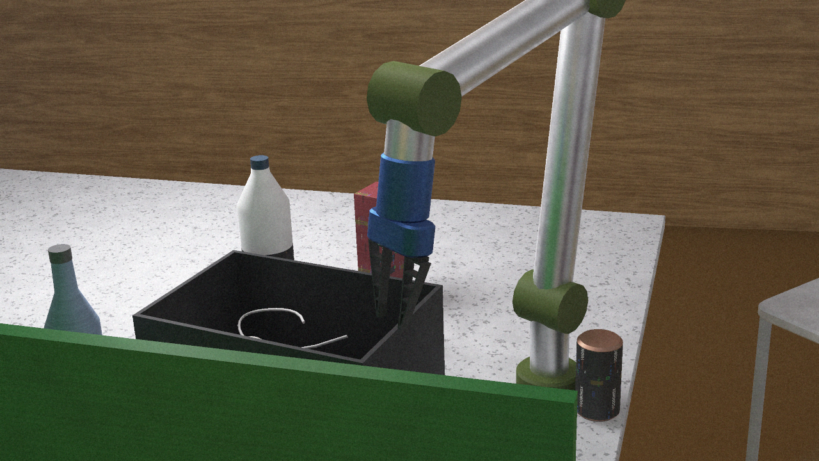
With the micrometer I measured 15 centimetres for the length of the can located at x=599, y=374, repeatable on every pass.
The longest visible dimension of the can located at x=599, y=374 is 15 centimetres.
